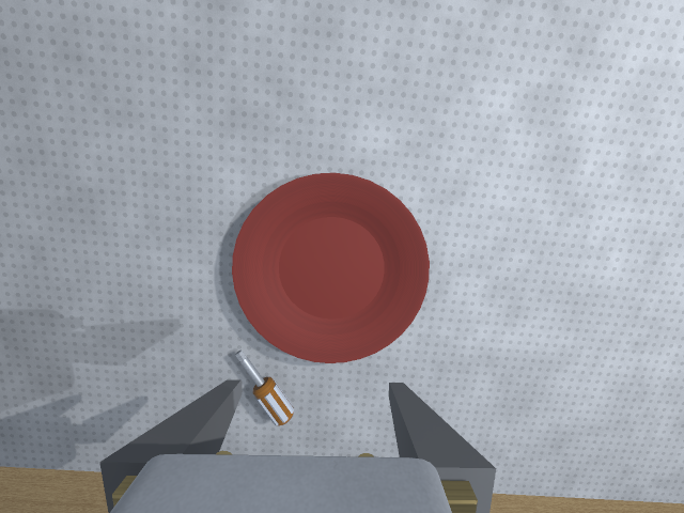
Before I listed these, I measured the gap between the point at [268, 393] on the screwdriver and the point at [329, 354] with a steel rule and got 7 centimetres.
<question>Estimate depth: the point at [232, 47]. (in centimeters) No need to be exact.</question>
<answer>roughly 23 centimetres</answer>
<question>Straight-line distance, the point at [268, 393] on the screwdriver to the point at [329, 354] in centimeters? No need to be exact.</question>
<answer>7 centimetres</answer>
